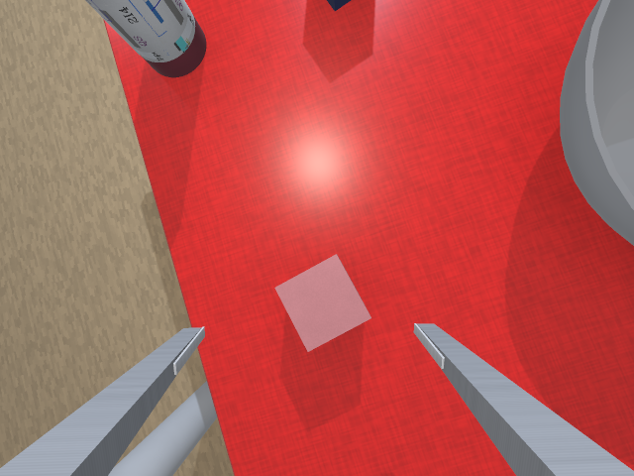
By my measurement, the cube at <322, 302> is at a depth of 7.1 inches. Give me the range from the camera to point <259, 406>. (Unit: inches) 8.9 inches.
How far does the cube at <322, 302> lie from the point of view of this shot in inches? 7.1 inches.
